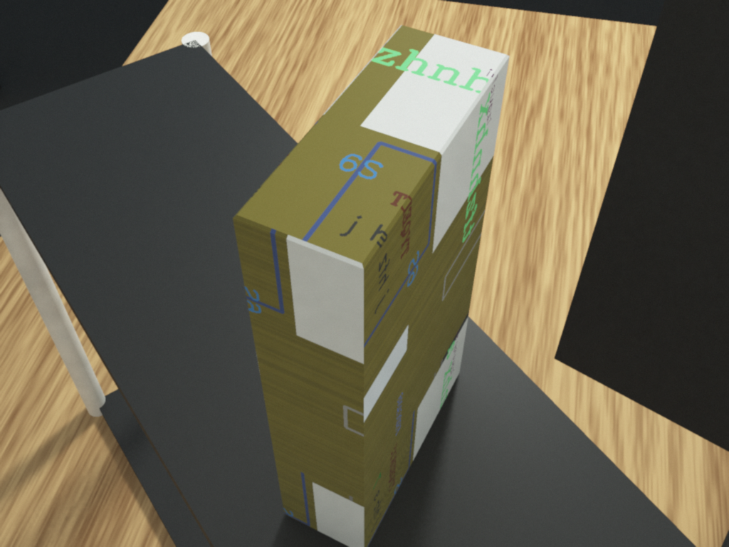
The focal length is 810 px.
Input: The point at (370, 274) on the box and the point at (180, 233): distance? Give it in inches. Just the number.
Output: 9.9
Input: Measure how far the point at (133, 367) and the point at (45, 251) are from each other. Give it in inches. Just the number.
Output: 3.6
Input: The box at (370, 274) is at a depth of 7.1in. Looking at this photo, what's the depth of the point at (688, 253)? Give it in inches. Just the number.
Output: 18.3
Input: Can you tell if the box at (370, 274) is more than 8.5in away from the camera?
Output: no
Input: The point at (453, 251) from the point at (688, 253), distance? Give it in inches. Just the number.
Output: 10.5
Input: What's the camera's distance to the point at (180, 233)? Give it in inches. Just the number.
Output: 15.7
